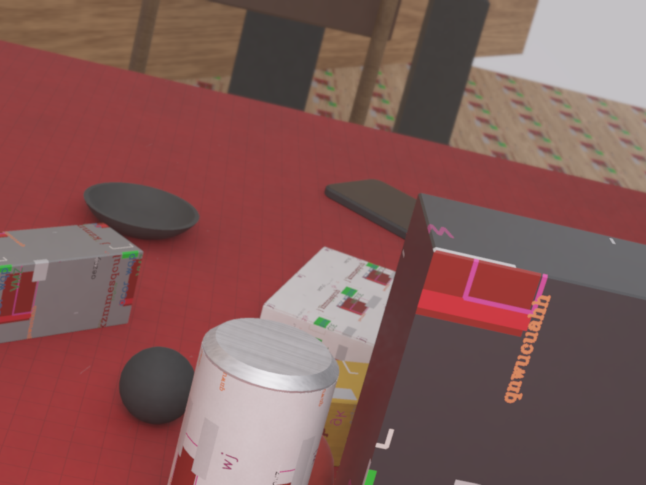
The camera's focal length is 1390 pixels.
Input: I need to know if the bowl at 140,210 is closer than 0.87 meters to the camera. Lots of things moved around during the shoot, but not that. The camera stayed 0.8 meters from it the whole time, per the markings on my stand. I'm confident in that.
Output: yes
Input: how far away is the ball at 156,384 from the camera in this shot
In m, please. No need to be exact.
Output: 0.57 meters
